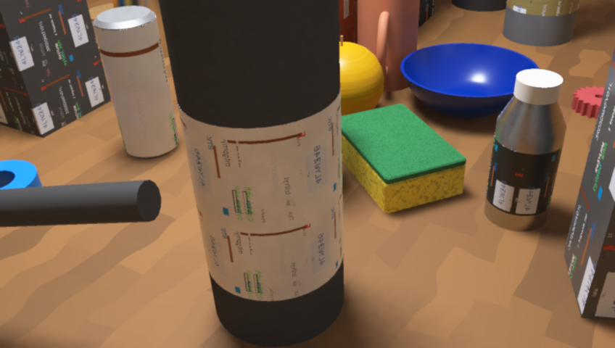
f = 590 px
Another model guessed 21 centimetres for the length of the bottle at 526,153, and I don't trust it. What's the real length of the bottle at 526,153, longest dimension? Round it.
12 centimetres.
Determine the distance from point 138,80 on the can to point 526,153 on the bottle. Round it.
33 centimetres.
